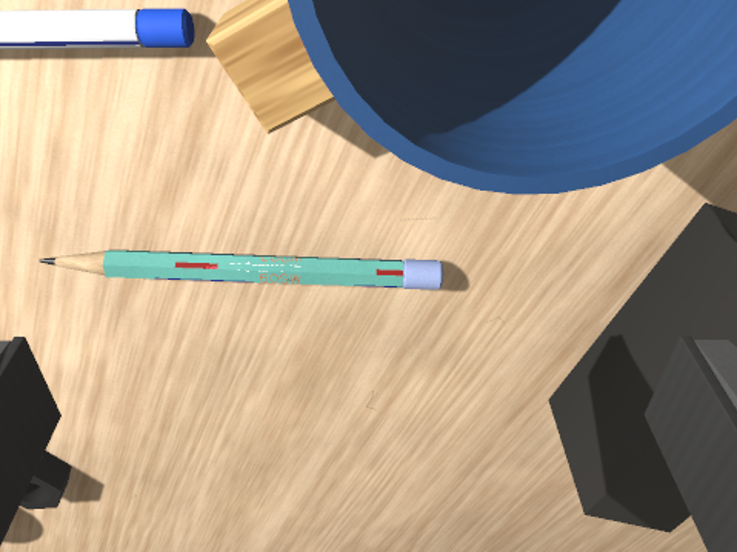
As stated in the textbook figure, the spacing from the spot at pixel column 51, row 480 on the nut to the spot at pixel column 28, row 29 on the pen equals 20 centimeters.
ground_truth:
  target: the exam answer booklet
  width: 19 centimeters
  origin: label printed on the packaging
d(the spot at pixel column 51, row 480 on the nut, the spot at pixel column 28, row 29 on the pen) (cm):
20
